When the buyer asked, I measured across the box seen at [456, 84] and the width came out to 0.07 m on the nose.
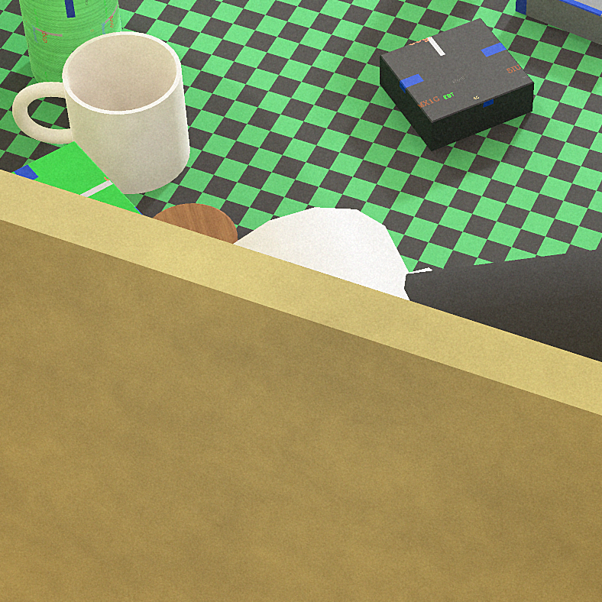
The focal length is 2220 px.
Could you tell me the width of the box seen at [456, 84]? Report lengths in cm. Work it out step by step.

Real span ≈ 7.0 cm (as stated)
So the width is 7.0 cm.
